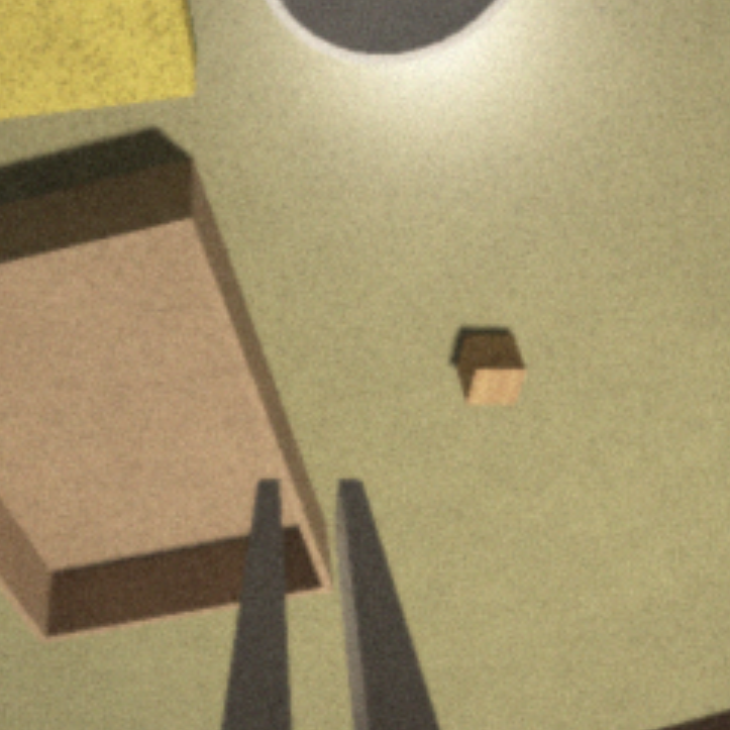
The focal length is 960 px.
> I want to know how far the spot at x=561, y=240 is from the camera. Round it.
42 cm
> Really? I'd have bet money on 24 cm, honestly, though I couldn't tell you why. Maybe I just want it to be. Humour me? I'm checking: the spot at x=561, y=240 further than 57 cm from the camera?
no
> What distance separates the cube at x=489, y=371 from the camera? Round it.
44 cm
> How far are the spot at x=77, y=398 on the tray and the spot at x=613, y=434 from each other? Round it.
27 cm
